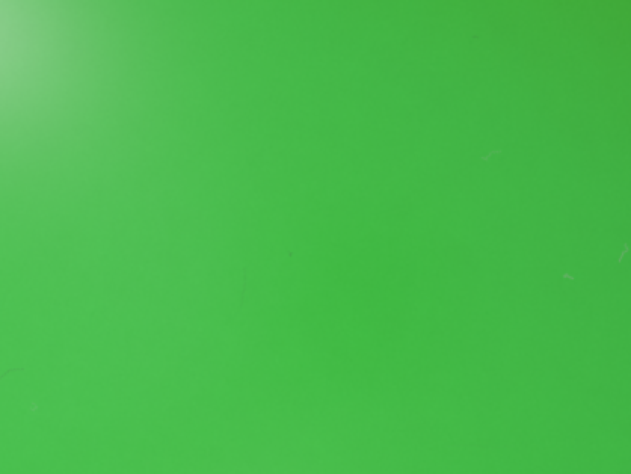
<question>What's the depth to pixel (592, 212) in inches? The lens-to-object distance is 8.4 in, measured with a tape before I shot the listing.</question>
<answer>8.4</answer>
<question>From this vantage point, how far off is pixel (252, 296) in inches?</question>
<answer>8.7</answer>
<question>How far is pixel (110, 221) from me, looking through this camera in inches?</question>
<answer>8.7</answer>
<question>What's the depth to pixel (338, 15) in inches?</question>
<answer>8.4</answer>
